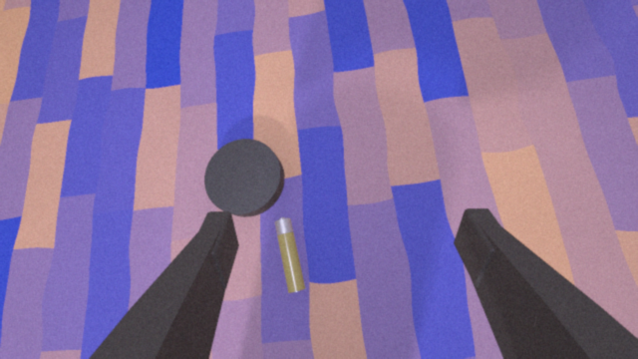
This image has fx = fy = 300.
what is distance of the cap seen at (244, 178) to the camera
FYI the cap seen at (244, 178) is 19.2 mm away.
I think there's been a mix-up: it looks like 19.2 centimeters, not 19.2 mm.
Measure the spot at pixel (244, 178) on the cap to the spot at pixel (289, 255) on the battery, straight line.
5.8 centimeters
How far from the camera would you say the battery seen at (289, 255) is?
17.9 centimeters
